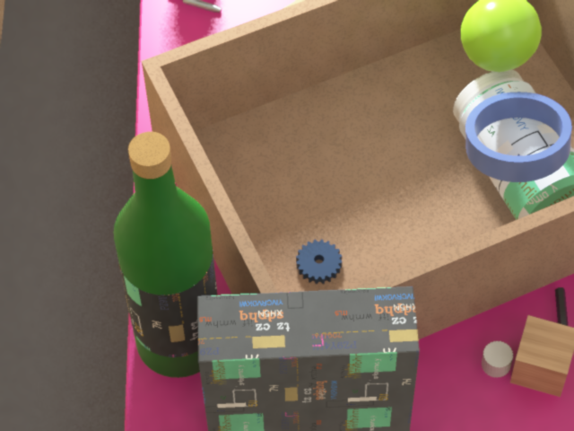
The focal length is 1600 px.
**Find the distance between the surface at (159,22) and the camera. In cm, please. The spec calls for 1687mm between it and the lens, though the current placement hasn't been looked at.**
about 160.2cm

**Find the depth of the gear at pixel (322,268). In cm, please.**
about 143.8cm

